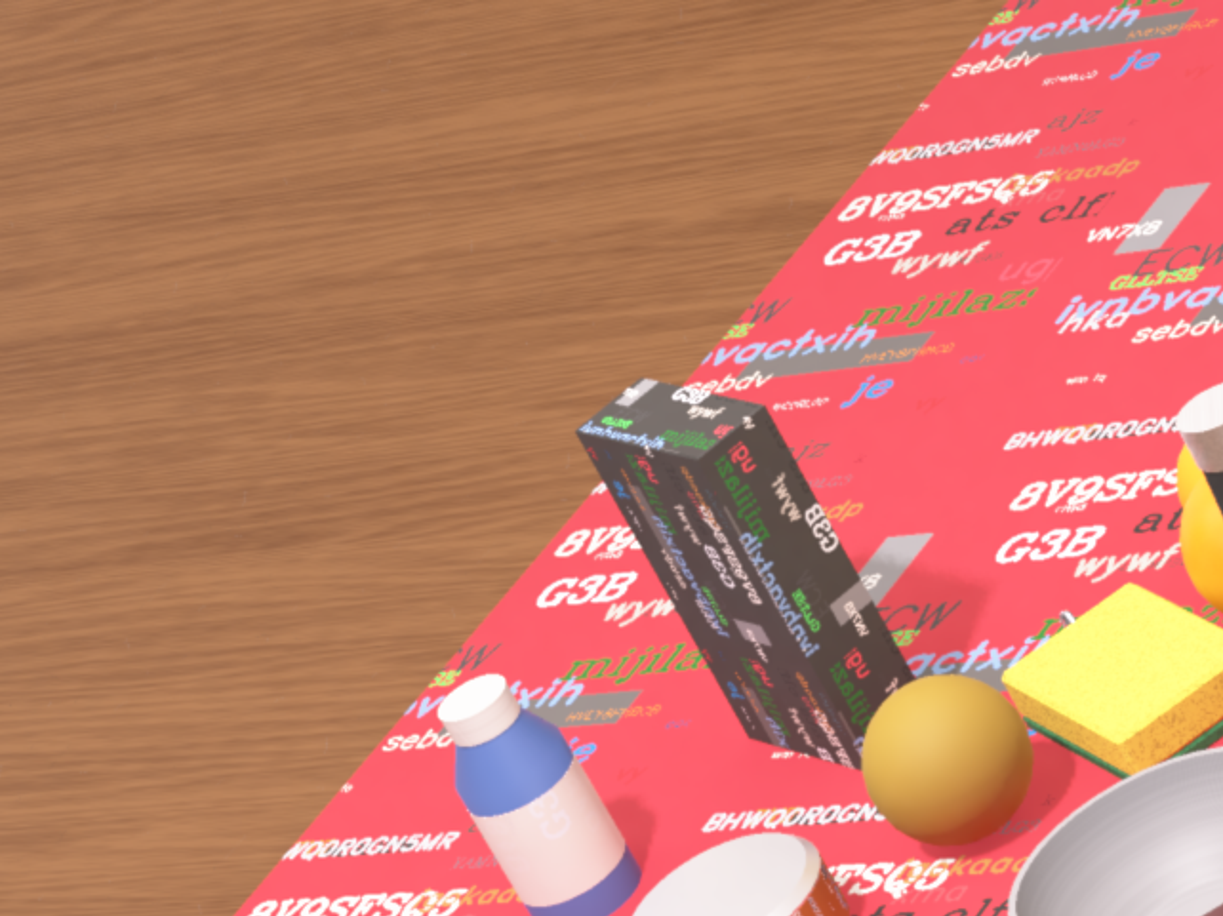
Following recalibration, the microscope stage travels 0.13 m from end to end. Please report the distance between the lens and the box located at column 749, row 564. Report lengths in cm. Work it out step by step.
Actual span ≈ 17.3 cm
Edges: (648, 380), (860, 754)
Span in the image = √((860 − 648)² + (754 − 380)²) = 430 px
Focal length ≈ 7000 px
Distance from the camera = focal length × actual span ÷ span in the image = 7000 × 17.3 ÷ 430 = 281.6 cm
